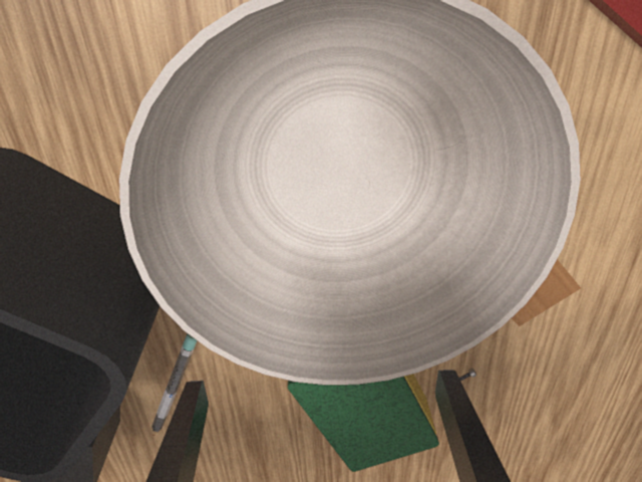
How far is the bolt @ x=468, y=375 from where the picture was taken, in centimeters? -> It's 30.3 centimeters away.
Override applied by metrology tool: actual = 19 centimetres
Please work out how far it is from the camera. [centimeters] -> 19 centimeters.
